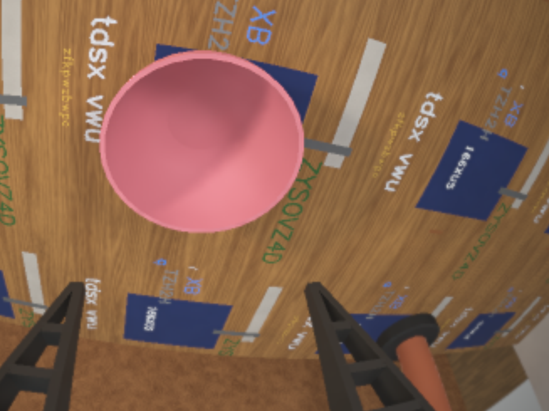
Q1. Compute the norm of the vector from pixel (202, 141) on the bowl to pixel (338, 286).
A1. The 3D distance between pixel (202, 141) on the bowl and pixel (338, 286) comes to 22 cm.

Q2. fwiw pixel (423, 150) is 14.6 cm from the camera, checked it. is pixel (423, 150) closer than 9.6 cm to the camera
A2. No

